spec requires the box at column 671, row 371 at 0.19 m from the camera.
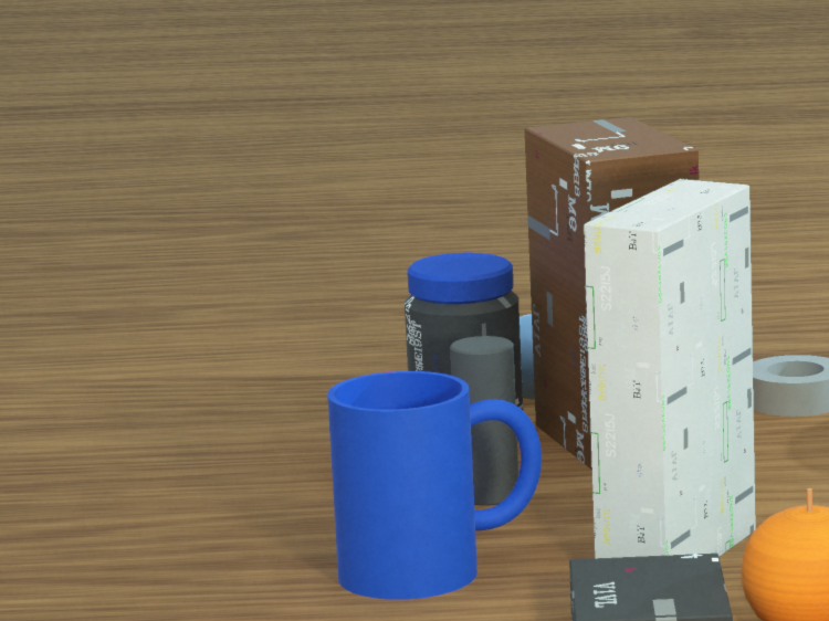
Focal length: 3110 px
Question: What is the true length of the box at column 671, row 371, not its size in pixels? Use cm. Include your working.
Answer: Distance from the camera ≈ 145.6 cm
Endpoints: (666, 186), (672, 554)
Size in pixels = √((672 − 666)² + (554 − 186)²) = 368 px
Physical size = distance from the camera × size in pixels ÷ focal length = 145.6 × 368 ÷ 3110 = 17.2 cm
